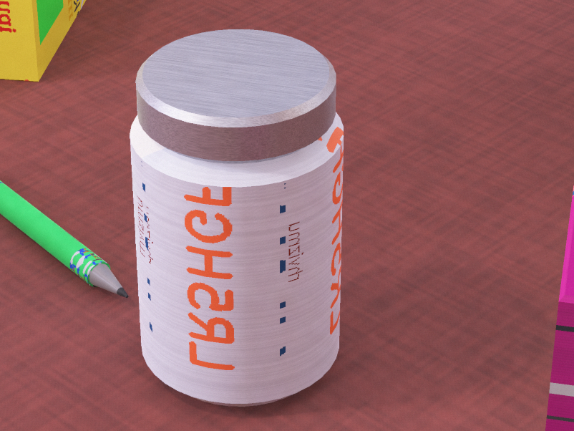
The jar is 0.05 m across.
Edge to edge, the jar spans 0.05 m.
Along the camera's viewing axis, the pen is 0.49 m out.
